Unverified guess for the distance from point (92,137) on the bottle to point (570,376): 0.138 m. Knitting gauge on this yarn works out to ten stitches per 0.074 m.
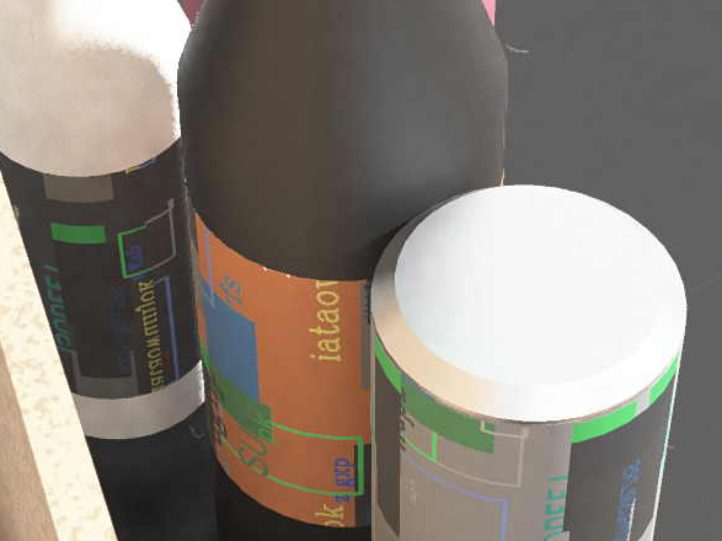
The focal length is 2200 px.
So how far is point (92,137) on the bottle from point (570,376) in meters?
0.132 m.

